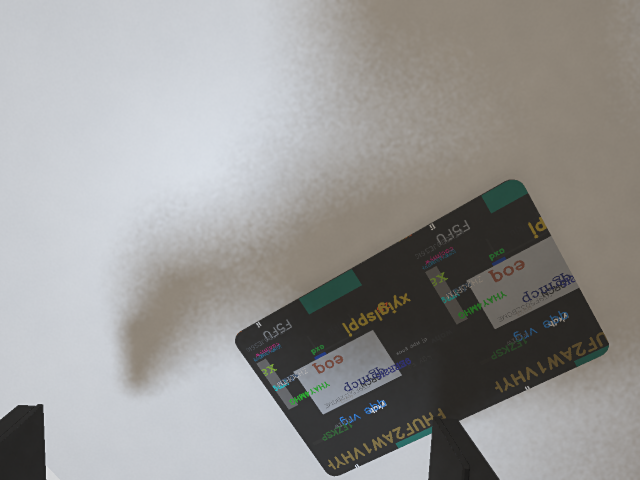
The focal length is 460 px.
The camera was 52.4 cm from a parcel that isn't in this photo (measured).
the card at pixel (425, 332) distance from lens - 12.5 cm
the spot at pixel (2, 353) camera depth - 13.2 cm
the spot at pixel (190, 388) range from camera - 13.3 cm
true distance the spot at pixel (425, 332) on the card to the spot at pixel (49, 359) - 11 cm
